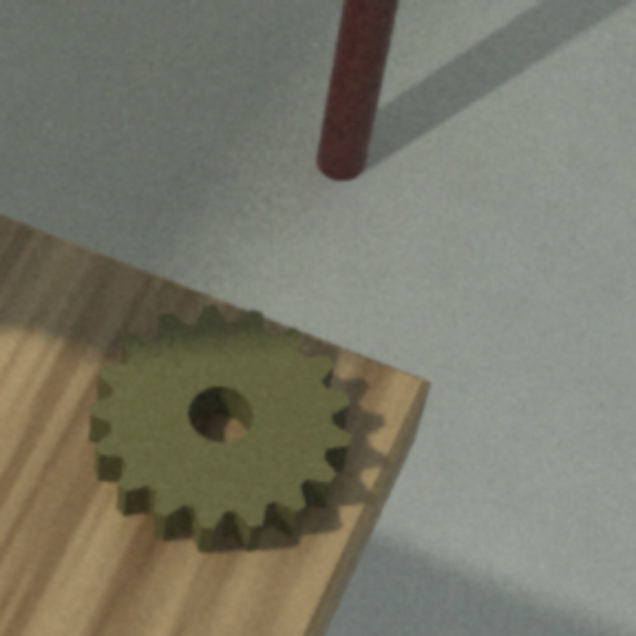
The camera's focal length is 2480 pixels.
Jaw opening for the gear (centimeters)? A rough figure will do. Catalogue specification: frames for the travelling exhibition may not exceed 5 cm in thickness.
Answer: 6 cm
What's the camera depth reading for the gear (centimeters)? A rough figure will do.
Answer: 55 cm
